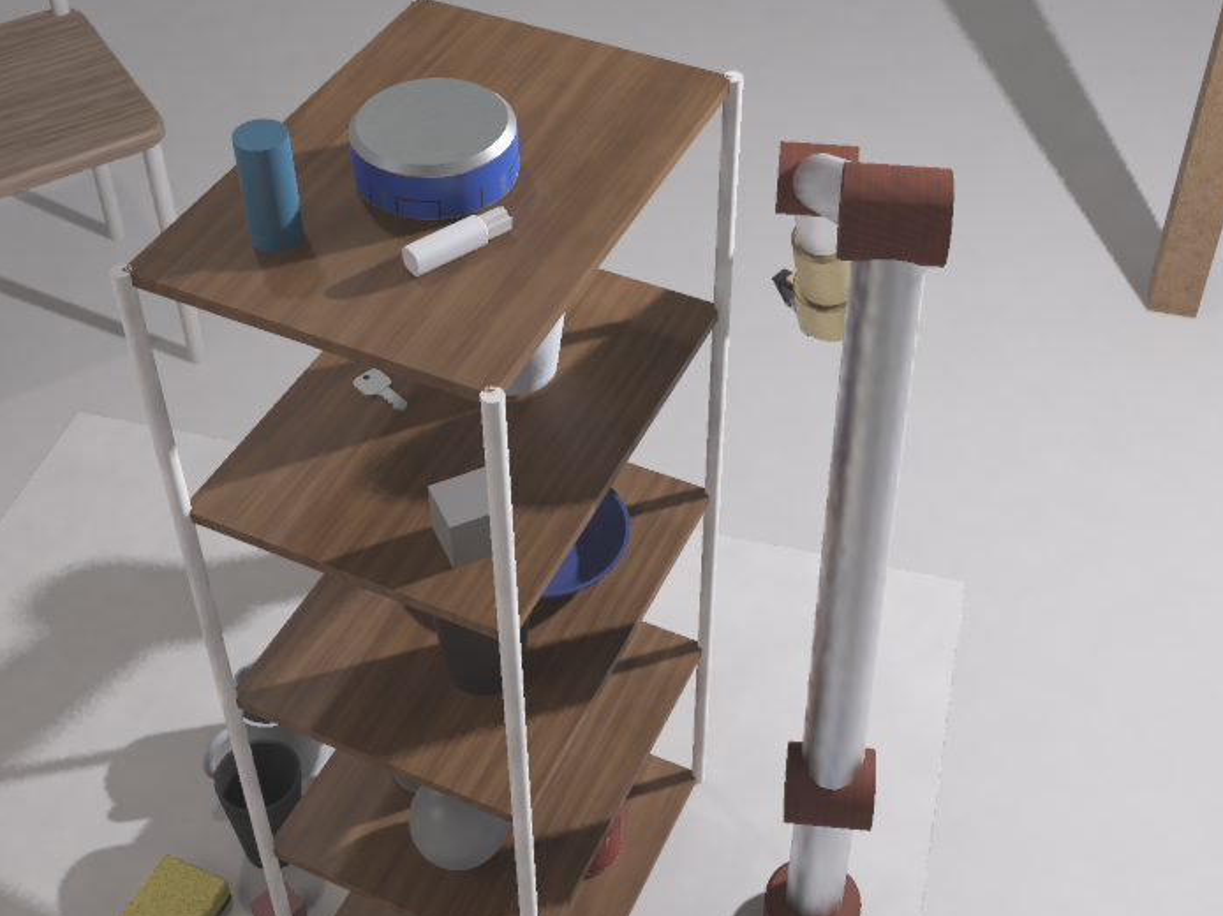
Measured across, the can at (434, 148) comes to 3.2 inches.
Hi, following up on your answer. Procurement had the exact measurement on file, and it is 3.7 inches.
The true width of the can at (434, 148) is 3.7 inches.
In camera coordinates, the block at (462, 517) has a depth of 39.8 inches.
